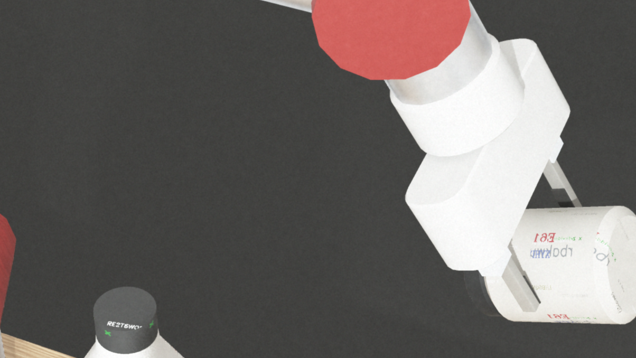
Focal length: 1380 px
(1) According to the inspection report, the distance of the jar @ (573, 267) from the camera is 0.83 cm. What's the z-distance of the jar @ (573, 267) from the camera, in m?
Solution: 0.83 cm can't be right. It looks like about 0.827 metres.
